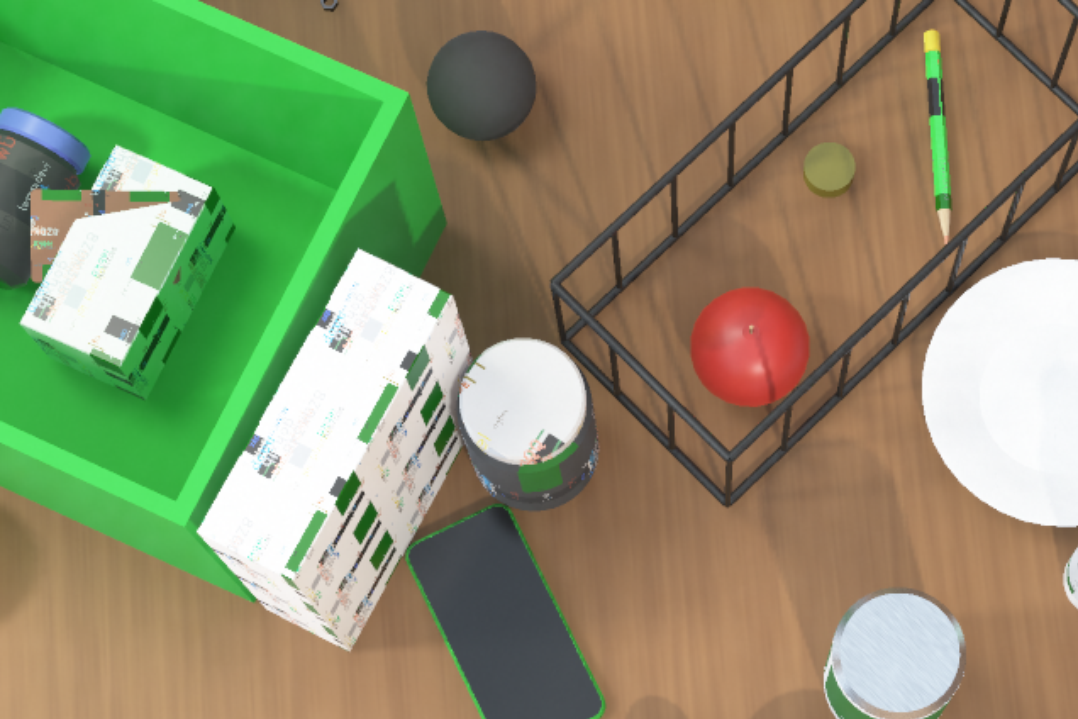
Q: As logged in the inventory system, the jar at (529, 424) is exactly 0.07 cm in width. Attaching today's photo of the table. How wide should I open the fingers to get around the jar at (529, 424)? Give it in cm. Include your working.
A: 0.07 cm can't be right, so I'll go by the picture.
Depth ≈ 147.9 cm
Endpoints: (463, 435), (594, 413)
Span in pixels = √((594 - 463)² + (435 - 413)²) = 133 px
Focal length ≈ 2660 px
Physical span = depth × span in pixels / focal length = 147.9 × 133 / 2660 = 7.4 cm
